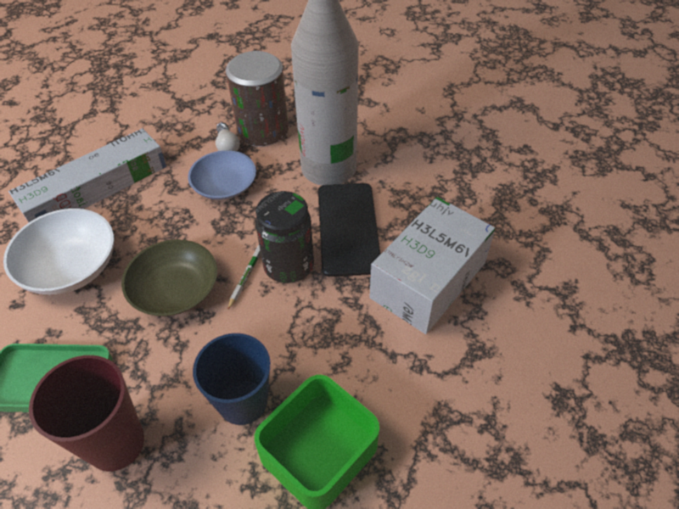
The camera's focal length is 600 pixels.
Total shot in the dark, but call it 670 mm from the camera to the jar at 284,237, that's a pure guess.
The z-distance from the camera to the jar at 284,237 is 630 mm.
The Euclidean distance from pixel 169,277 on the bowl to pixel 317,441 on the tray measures 264 mm.
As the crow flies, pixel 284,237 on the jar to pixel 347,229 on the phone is 126 mm.
